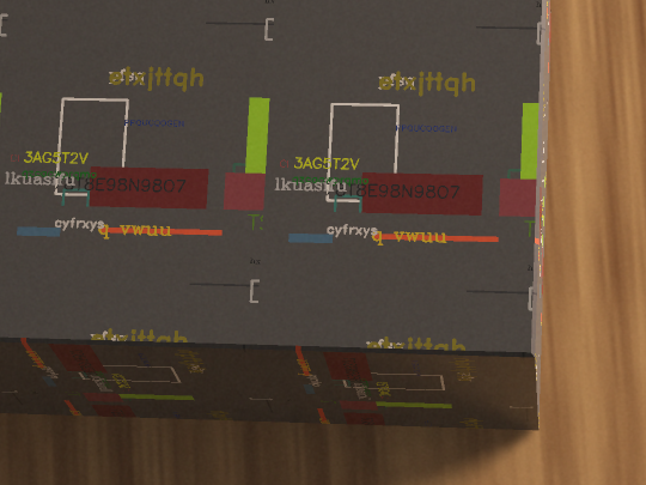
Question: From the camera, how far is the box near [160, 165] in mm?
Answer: 593

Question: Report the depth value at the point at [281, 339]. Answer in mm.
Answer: 581

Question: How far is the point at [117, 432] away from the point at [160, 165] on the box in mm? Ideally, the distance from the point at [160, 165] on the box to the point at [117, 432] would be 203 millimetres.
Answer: 81

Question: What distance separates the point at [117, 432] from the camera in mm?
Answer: 649

